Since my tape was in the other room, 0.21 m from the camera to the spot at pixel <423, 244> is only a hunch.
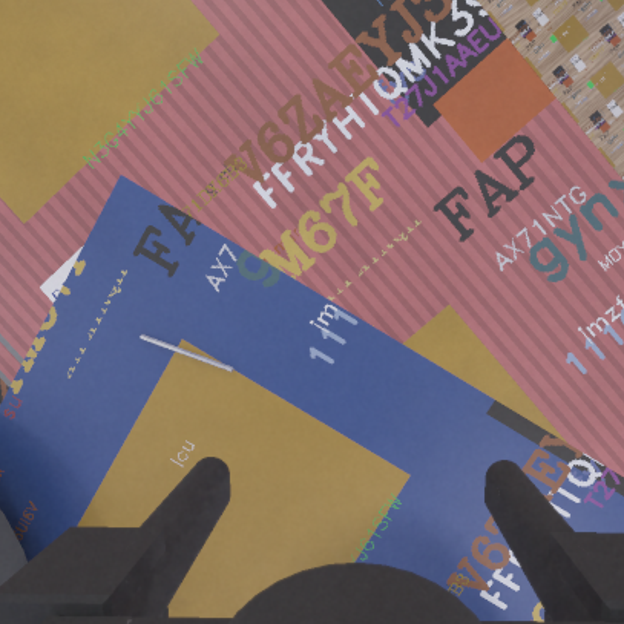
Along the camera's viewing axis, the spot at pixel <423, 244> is 0.201 m out.
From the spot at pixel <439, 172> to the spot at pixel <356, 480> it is 0.189 m.
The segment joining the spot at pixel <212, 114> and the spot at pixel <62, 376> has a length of 0.182 m.
